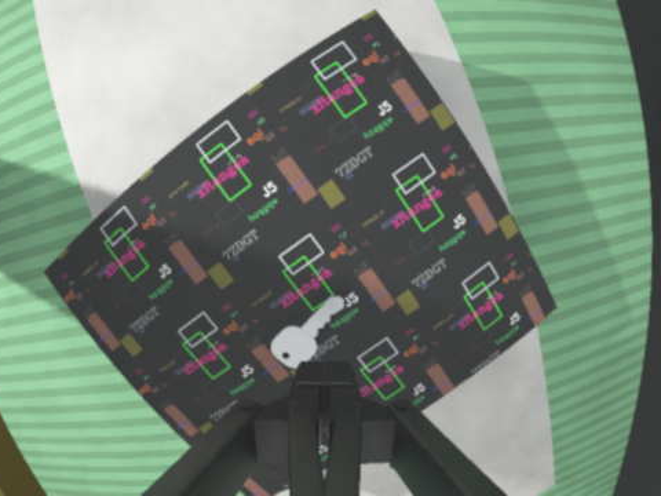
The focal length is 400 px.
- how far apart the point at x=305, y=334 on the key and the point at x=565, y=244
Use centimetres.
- About 20.1 centimeters.
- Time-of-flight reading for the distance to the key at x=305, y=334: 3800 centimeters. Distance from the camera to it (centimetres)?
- That 3800 centimeters doesn't fit this picture. I'd estimate 19.2 centimeters.
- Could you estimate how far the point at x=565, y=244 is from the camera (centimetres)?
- About 25.6 centimeters.
